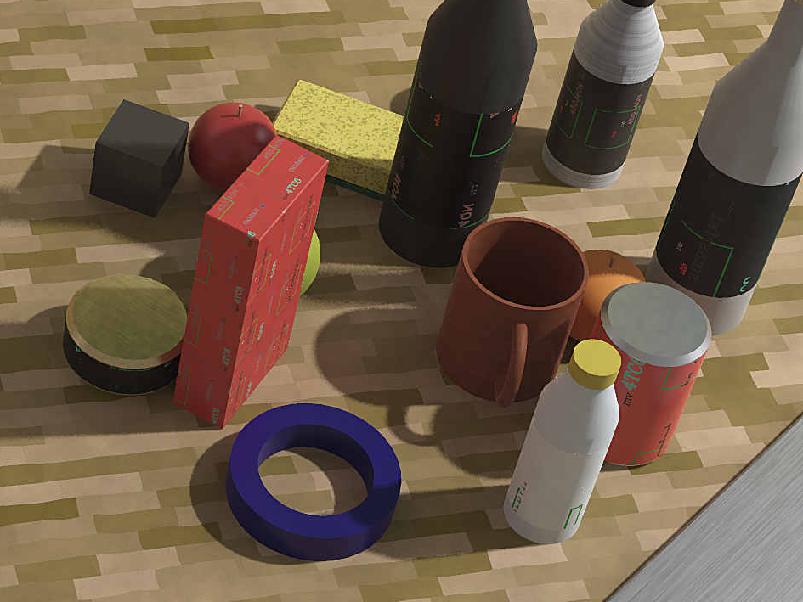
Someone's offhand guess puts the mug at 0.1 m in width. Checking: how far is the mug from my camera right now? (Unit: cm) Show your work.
Actual span ~ 8.4 cm
Opposite edges: (451, 291), (570, 330)
Apparent span = sqrt((570 - 451)**2 + (330 - 291)**2) = 125 px
Focal length ~ 2440 px
Depth = focal length * actual span / apparent span = 2440 * 8.4 / 125 = 164.0 cm
